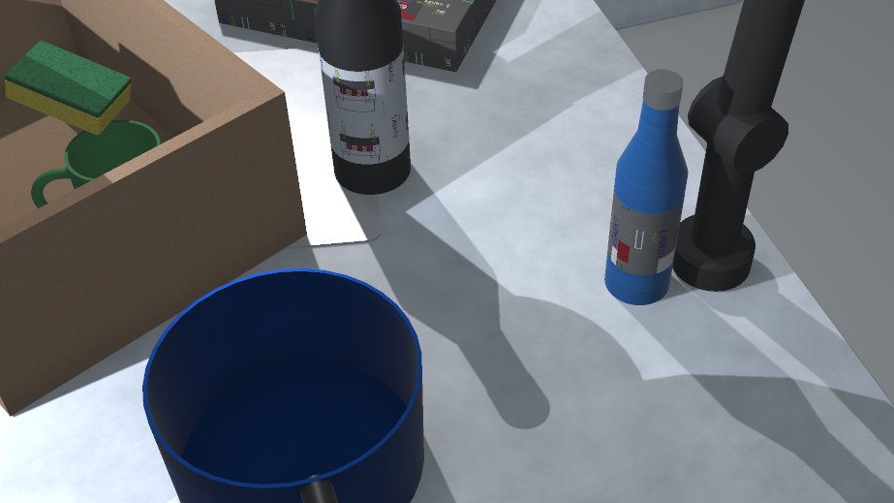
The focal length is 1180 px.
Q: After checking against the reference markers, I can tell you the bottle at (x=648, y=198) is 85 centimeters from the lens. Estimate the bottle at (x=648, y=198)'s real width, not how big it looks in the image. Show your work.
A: Distance ~ 85.0 cm (given)
Endpoints: (614, 183), (684, 191)
Span in pixels = sqrt((684 - 614)**2 + (191 - 183)**2) = 70 px
Physical span = distance * span in pixels / focal length = 85.0 * 70 / 1180 = 5.0 cm
